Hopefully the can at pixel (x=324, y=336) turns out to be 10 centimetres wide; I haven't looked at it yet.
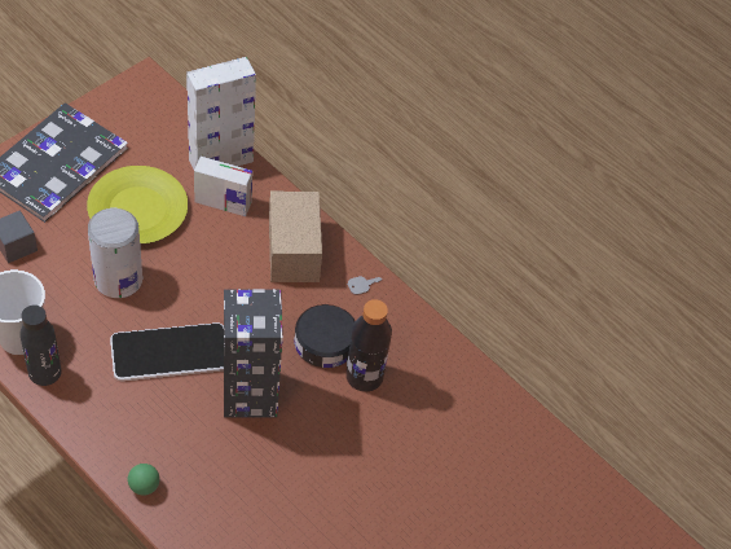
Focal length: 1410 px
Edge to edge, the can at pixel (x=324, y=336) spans 7 centimetres.
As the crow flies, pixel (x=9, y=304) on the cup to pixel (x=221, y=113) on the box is 39 centimetres.
